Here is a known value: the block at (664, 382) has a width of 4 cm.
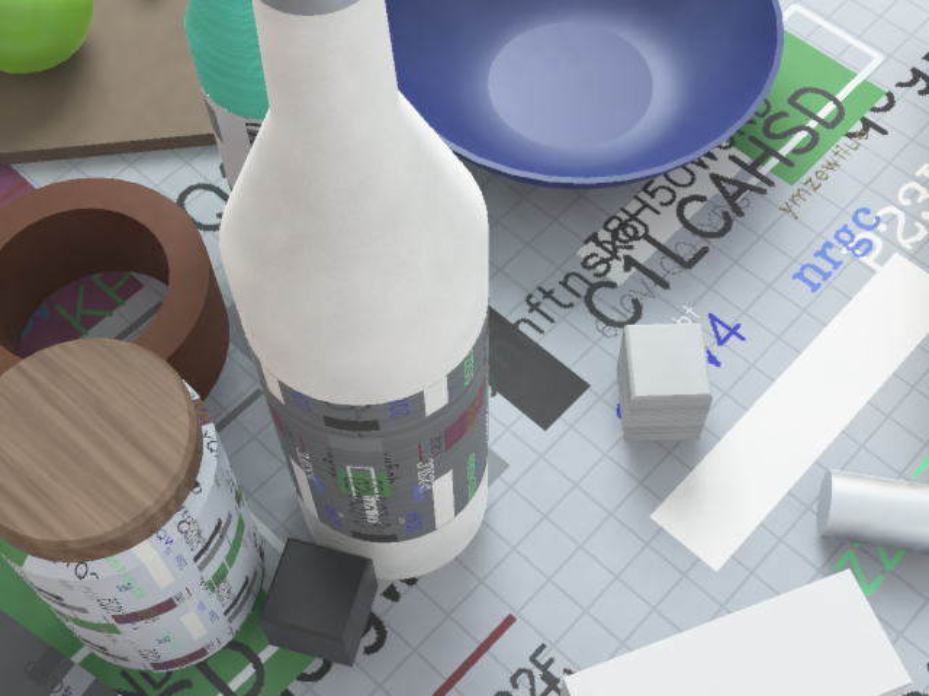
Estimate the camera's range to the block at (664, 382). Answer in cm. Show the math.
Real size ≈ 4.0 cm (from the question)
Opposite edges: (619, 383), (709, 380)
Size in the image = √((709 − 619)² + (383 − 380)²) = 90 px
Focal length ≈ 1280 px
Distance = focal length × real size / size in the image = 1280 × 4.0 / 90 = 56.9 cm
